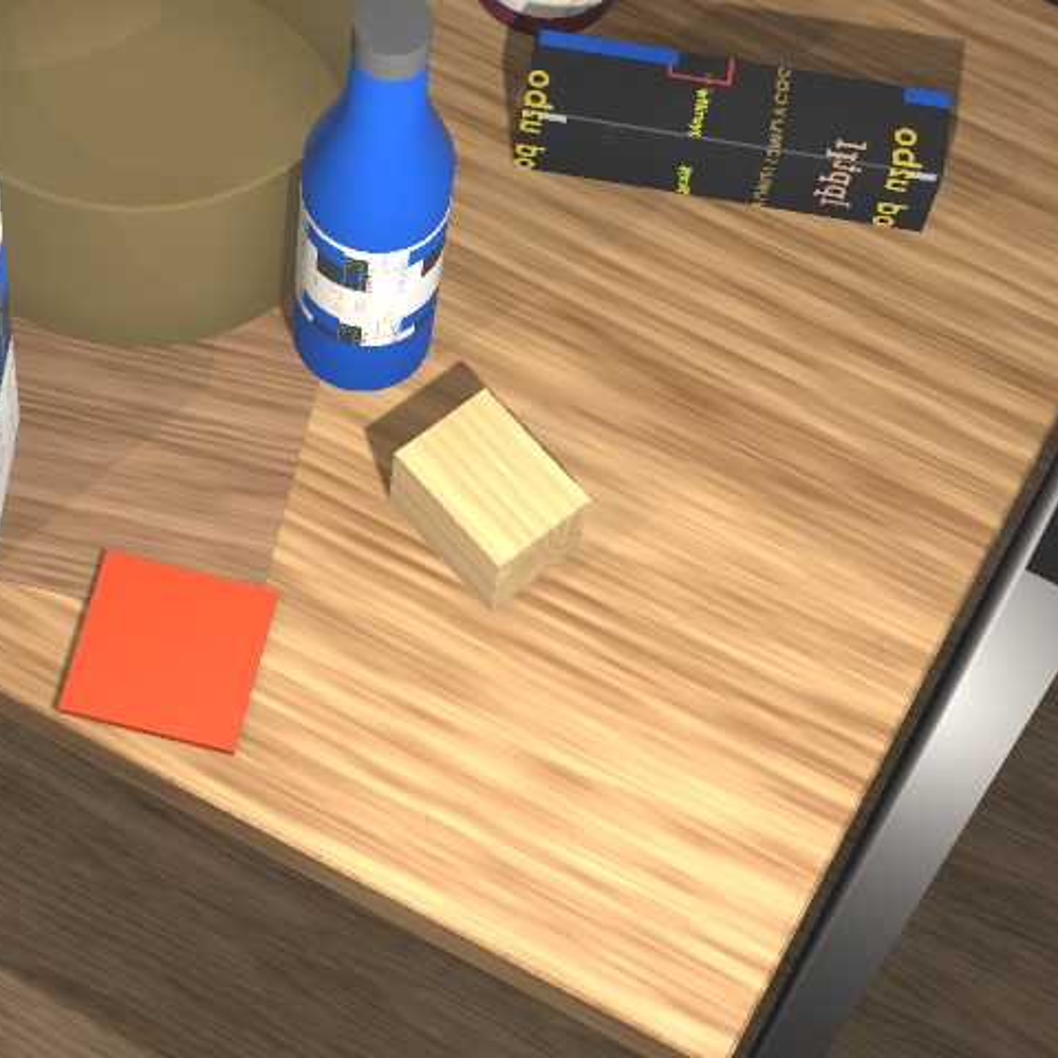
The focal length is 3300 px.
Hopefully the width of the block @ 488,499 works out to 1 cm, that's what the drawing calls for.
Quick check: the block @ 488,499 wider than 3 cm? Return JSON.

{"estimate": true}

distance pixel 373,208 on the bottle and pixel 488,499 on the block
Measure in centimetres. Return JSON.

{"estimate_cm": 14}

